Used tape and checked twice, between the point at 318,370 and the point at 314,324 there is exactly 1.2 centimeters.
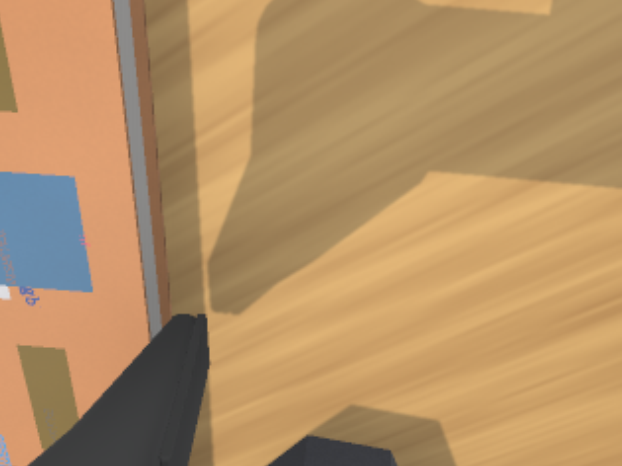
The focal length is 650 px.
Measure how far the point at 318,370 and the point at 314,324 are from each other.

1.2 centimeters

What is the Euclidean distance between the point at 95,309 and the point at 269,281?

Around 3.1 centimeters

